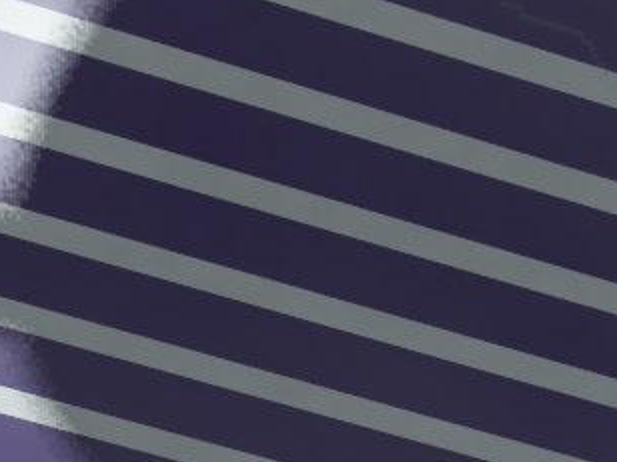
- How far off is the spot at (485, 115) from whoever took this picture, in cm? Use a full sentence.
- The spot at (485, 115) is at a depth of 11.2 cm.
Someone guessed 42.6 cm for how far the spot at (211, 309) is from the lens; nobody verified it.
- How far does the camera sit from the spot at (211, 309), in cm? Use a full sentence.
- In camera coordinates, the spot at (211, 309) has a depth of 11.5 cm.
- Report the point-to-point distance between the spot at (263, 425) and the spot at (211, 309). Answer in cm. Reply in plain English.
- Straight-line distance, the spot at (263, 425) to the spot at (211, 309): 1.4 cm.
